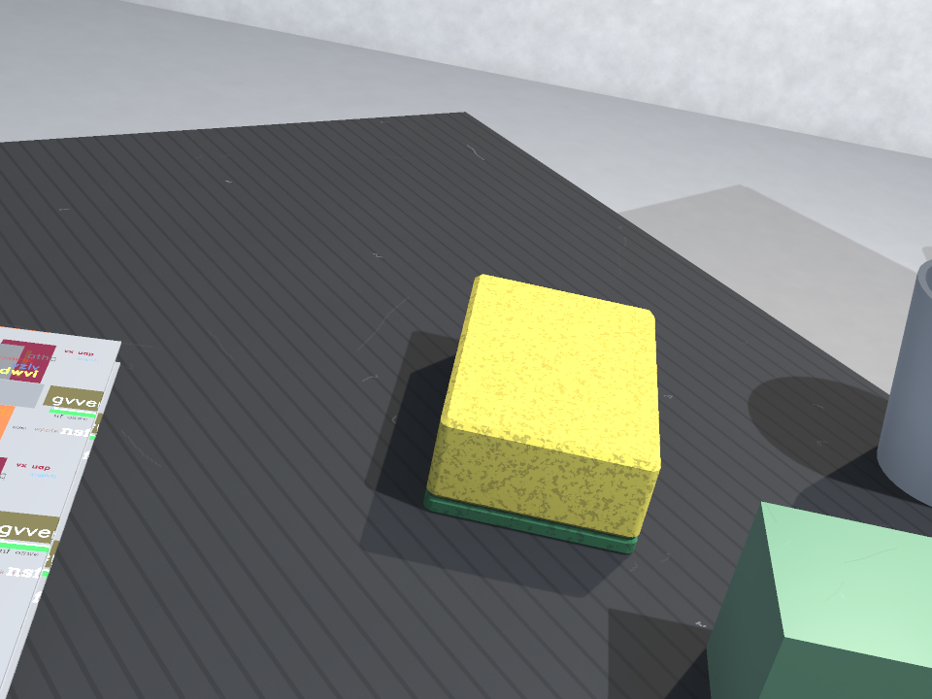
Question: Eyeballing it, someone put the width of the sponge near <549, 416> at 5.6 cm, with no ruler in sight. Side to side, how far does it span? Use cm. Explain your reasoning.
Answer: Distance ≈ 42.0 cm
Endpoints: (447, 390), (658, 436)
Size in pixels = sqrt((658 - 447)^2 + (436 - 390)^2) = 216 px
Focal length ≈ 1250 px
Physical size = distance * size in pixels / focal length = 42.0 * 216 / 1250 = 7.3 cm
